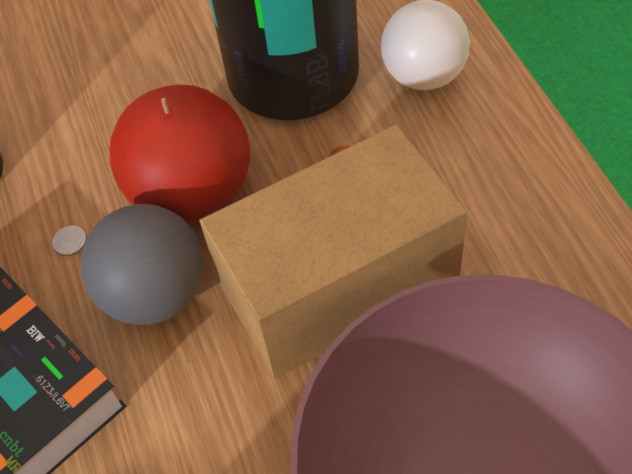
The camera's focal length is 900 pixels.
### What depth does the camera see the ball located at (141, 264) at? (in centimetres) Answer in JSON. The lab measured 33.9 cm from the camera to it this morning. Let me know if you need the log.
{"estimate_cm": 33.9}

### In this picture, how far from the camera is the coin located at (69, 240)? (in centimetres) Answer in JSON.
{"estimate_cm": 40}

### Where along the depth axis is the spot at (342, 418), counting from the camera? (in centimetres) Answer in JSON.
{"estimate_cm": 32.5}

